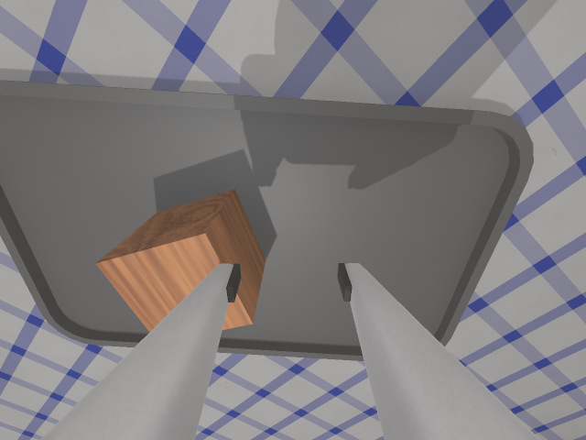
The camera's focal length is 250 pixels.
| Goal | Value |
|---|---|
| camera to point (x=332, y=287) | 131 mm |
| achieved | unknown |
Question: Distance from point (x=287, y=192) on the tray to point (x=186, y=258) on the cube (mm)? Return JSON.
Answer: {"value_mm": 62}

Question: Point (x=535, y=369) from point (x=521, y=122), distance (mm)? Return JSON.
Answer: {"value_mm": 202}

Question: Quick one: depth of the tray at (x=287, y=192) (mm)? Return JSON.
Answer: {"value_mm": 137}

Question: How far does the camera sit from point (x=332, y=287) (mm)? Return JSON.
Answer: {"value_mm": 165}

